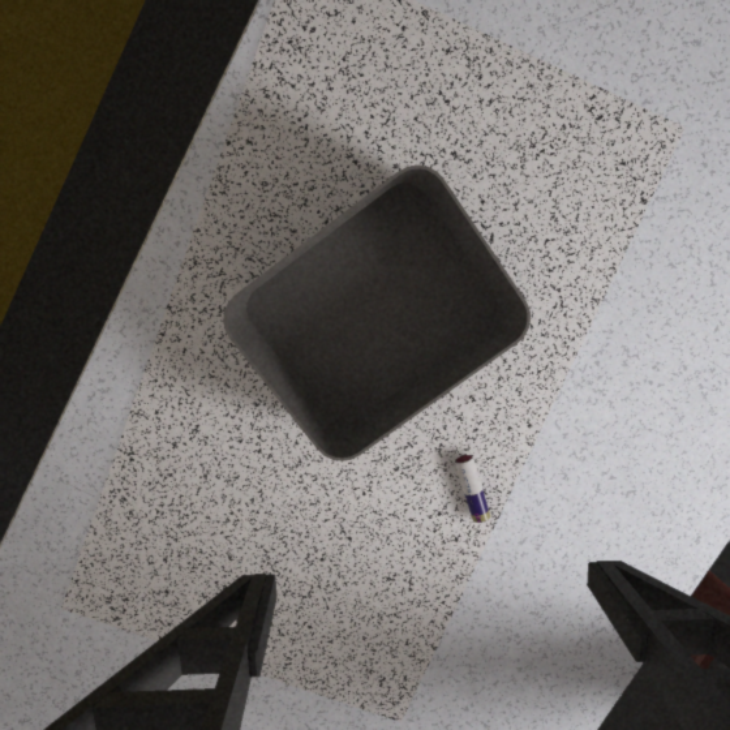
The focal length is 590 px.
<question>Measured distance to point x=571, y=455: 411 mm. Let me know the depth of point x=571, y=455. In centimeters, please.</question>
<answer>41.1</answer>
